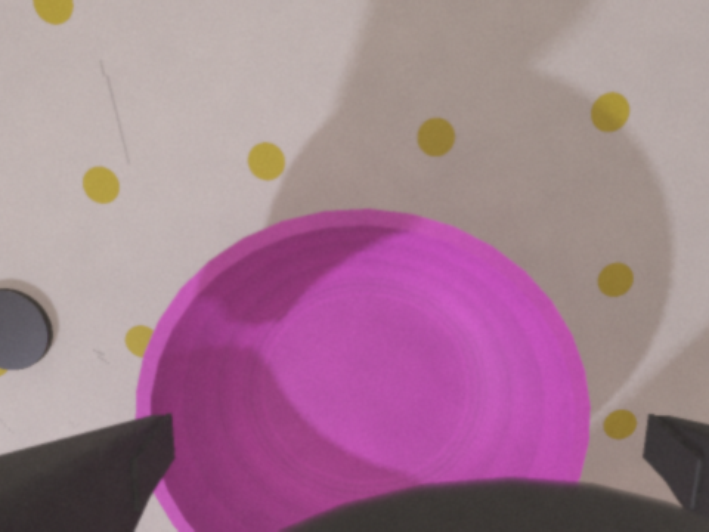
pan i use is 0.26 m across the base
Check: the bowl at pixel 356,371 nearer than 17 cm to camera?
yes
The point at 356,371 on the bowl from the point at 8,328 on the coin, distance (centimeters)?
about 8.2 cm
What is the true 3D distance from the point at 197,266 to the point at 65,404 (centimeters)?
about 4.9 cm
